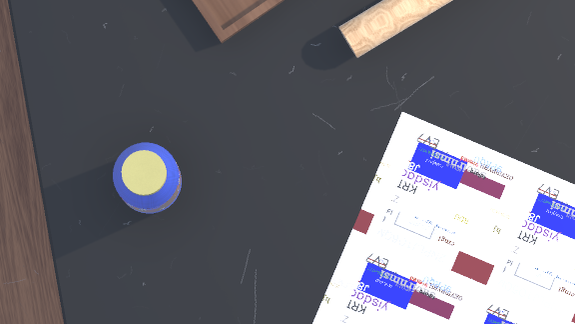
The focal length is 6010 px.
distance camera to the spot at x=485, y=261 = 4.14 meters
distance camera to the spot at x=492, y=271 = 4.14 meters
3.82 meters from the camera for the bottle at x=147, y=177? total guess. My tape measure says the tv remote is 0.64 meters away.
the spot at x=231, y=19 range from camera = 4.15 meters
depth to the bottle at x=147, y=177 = 4.04 meters
